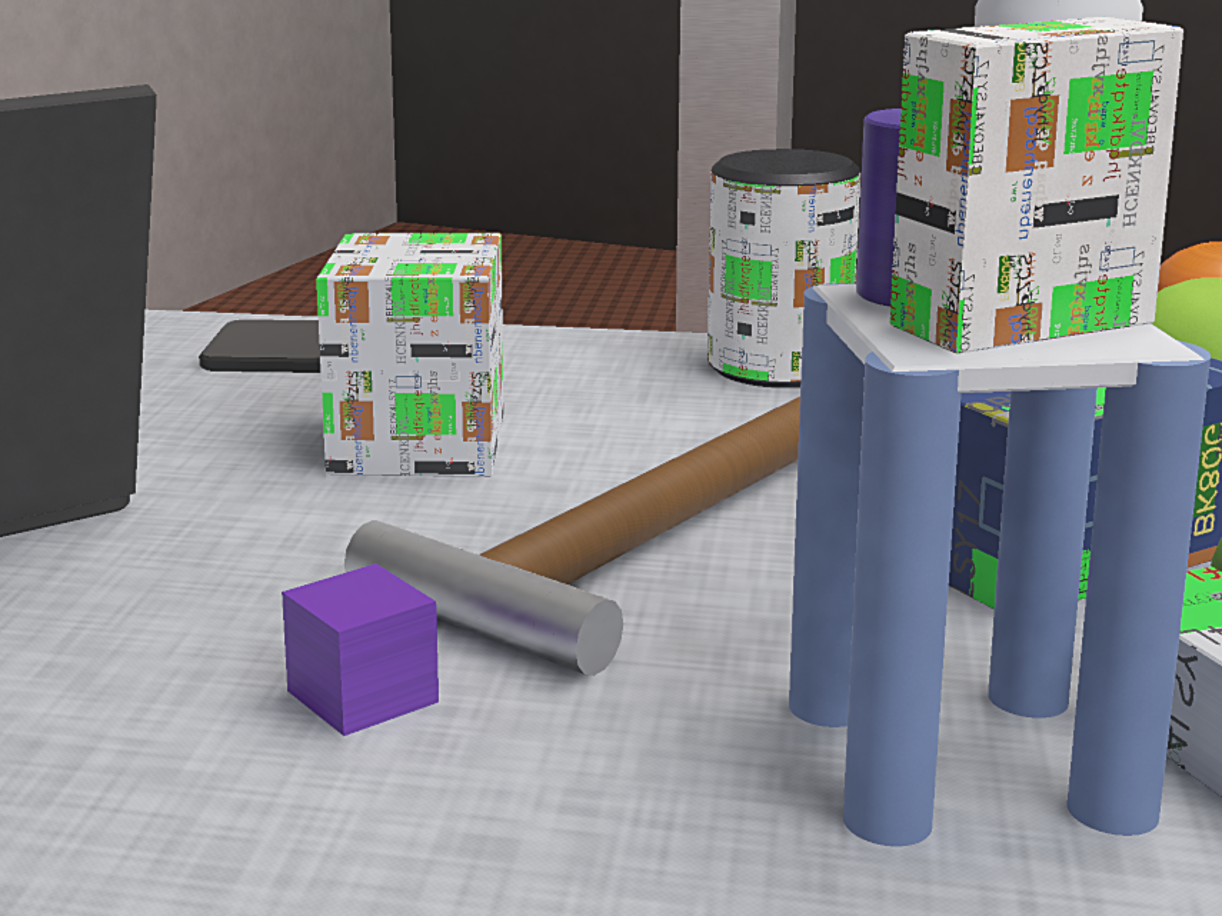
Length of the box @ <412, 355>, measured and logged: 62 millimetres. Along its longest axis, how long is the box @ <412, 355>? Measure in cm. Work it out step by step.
True size ≈ 6.2 cm (your figure)
So the length is 6.2 cm.
